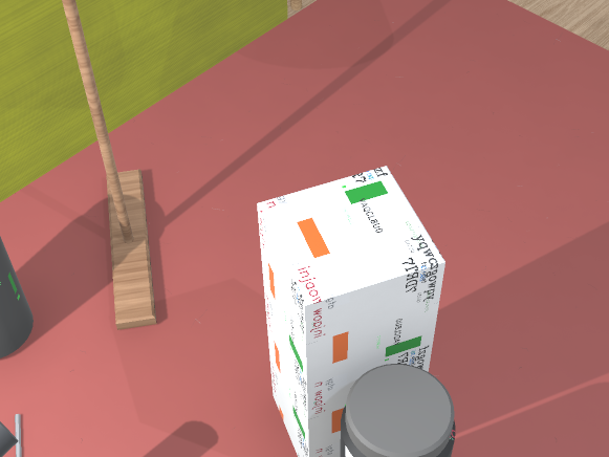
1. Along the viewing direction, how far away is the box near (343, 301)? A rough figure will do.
48 centimeters
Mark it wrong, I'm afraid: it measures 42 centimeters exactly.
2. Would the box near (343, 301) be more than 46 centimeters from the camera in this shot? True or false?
False
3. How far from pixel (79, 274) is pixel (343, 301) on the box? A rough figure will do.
29 centimeters
